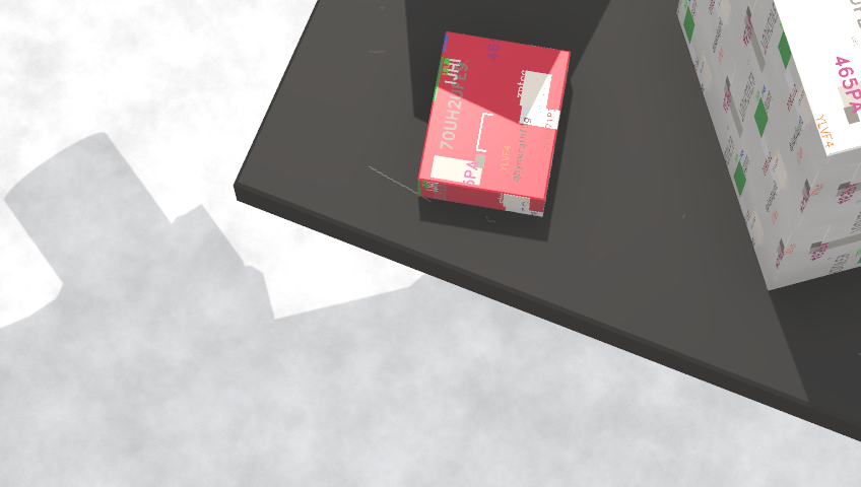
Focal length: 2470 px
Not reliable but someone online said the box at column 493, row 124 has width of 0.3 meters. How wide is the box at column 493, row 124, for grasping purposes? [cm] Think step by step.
Distance from the camera ≈ 125.6 cm
Edges: (431, 112), (557, 134)
Size in the image = √((557 − 431)² + (134 − 112)²) = 128 px
Actual size = distance from the camera × size in the image ÷ focal length = 125.6 × 128 ÷ 2470 = 6.5 cm
